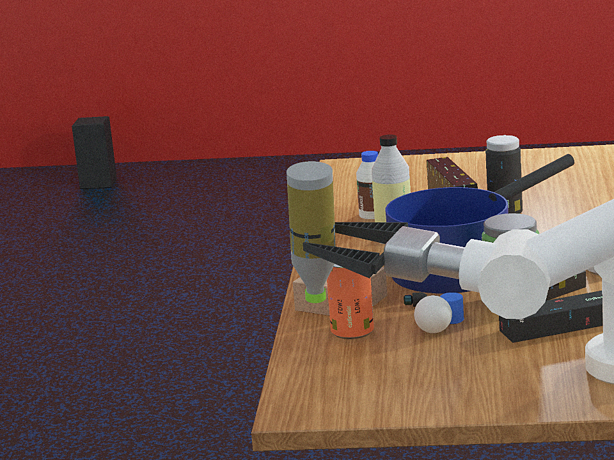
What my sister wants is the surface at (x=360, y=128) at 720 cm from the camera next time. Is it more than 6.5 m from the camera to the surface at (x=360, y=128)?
No.
